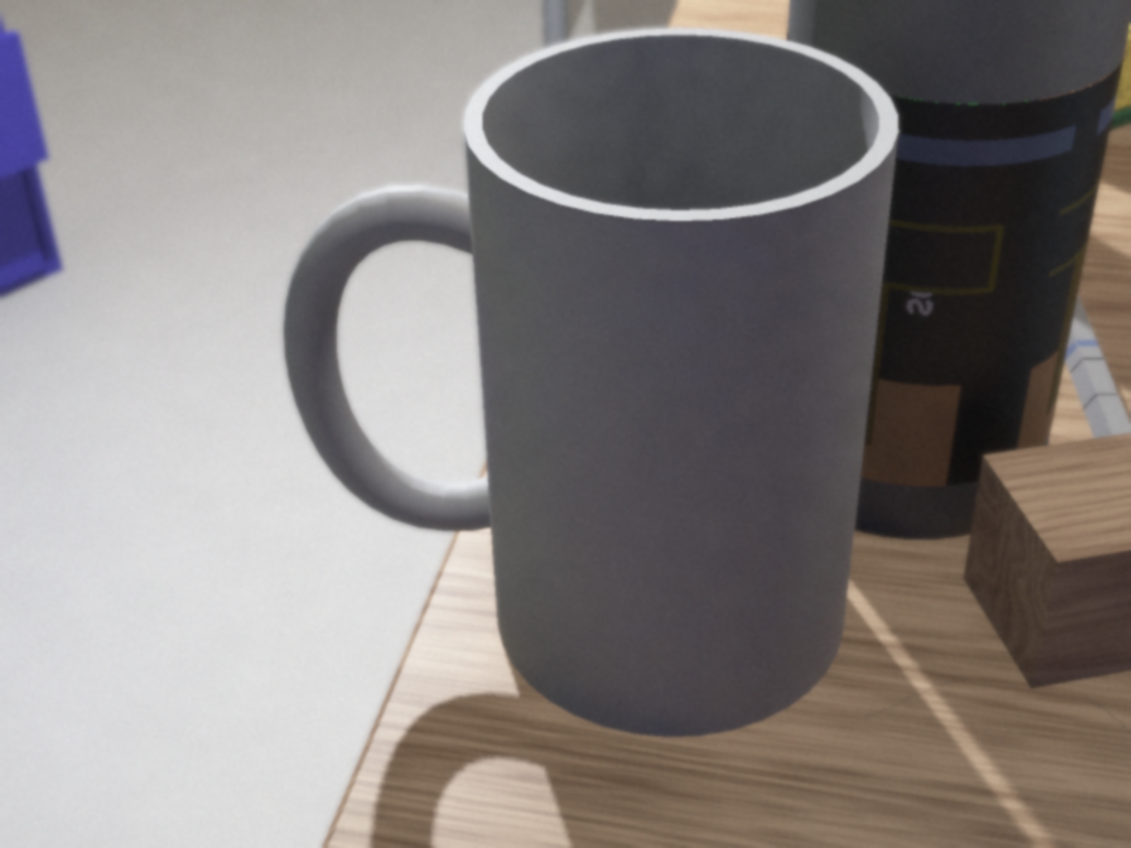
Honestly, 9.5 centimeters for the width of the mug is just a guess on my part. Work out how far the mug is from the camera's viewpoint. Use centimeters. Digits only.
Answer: 25.2
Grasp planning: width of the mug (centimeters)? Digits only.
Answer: 10.5
